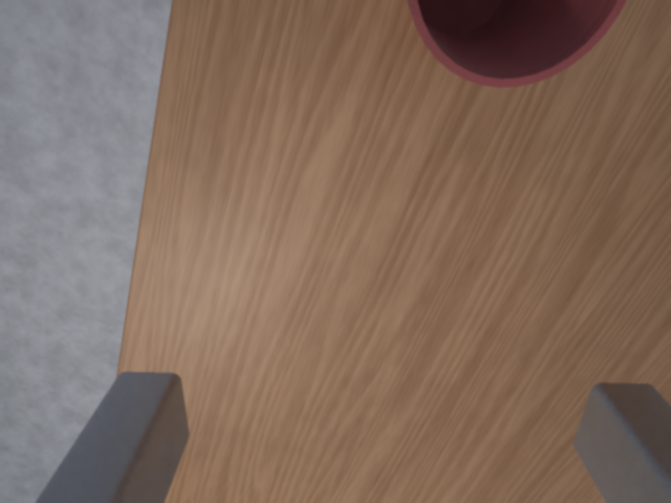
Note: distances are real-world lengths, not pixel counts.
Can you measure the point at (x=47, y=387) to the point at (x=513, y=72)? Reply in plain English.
Roughly 70.8 inches in a straight line.
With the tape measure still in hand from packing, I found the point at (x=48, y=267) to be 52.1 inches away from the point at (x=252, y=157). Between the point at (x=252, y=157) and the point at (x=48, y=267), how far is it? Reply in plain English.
That's given as 52.1 inches.
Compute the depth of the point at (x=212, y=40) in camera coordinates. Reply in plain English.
That's 9.6 inches.
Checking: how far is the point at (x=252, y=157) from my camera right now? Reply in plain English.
The depth is 10.8 inches.
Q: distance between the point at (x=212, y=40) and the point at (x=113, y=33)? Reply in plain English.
I get 39.3 inches.
